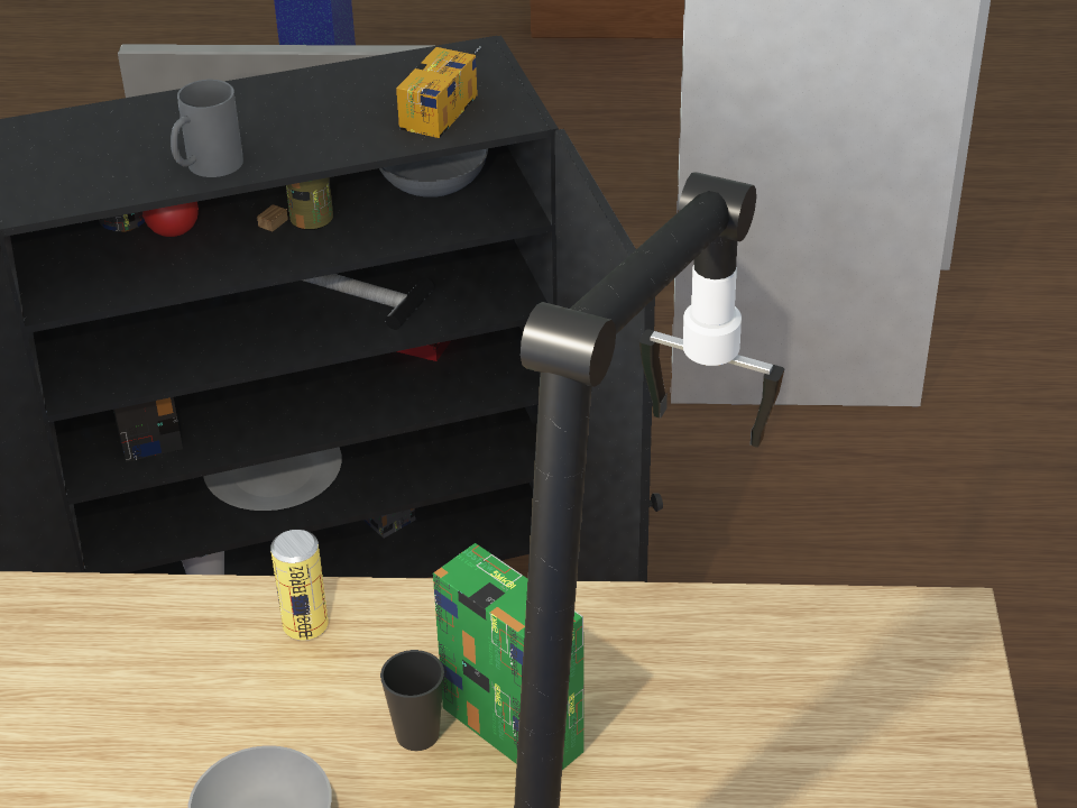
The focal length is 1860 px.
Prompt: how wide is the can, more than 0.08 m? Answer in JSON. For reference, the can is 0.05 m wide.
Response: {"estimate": false}

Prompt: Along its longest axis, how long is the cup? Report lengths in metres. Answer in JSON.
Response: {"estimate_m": 0.11}

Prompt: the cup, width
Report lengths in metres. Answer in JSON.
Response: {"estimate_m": 0.06}

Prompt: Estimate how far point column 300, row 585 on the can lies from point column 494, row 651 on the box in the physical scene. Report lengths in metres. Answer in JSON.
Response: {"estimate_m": 0.28}

